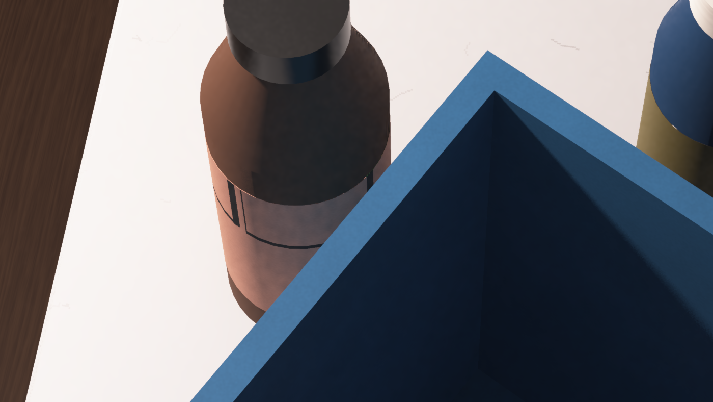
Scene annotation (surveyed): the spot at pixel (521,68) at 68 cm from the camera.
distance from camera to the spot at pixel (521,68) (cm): 68
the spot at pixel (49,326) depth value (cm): 65.1
